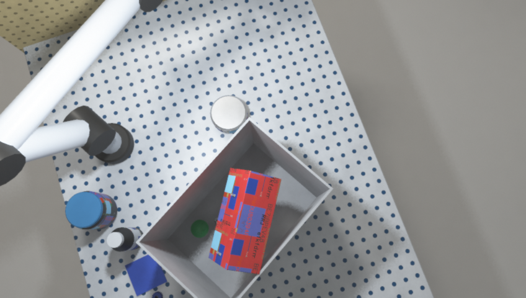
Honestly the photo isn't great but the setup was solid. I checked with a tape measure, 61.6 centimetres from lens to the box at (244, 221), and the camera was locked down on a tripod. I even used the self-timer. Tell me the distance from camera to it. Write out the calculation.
Depth = 61.6 cm (from the question)
No estimate is needed, so the answer is 61.6 cm.
